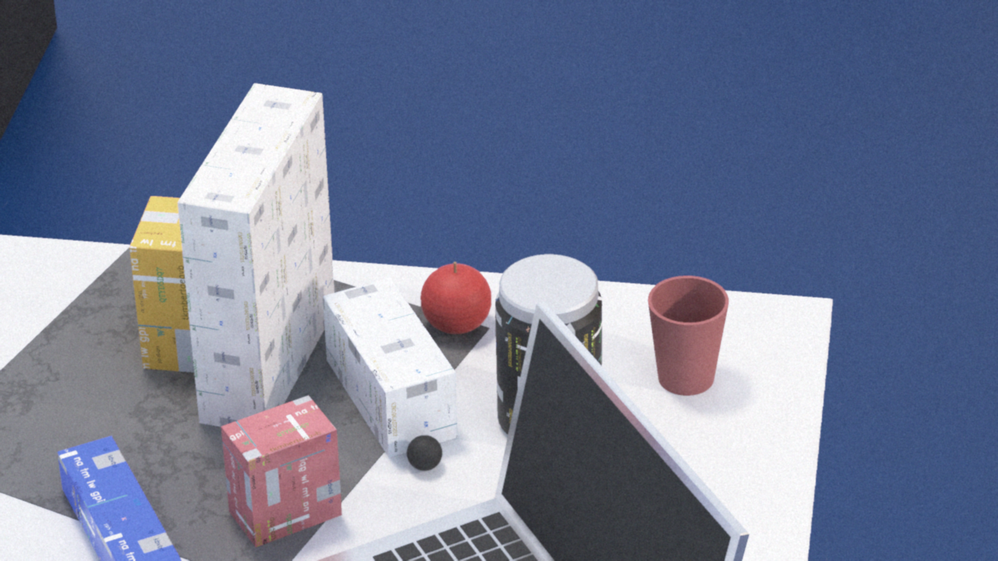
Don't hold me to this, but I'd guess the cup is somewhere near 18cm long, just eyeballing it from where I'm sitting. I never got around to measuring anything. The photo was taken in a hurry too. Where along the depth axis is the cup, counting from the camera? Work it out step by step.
Actual span ≈ 10.0 cm
Edge pixels: (688, 276), (688, 395)
Apparent span = 395 - 276 = 119 px
Focal length ≈ 2950 px
Distance = focal length · actual span / apparent span = 2950 · 10.0 / 119 = 247.9 cm
